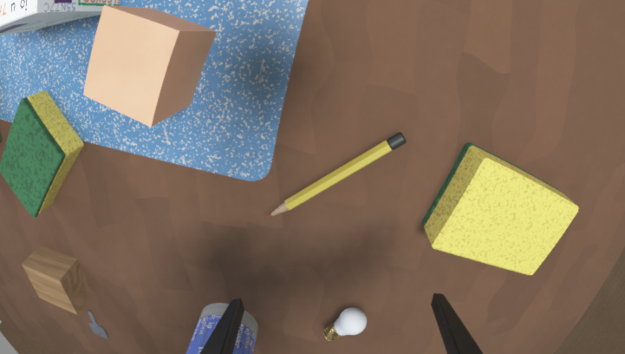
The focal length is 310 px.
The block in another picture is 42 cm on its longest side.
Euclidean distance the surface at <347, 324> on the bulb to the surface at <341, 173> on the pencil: 13 cm
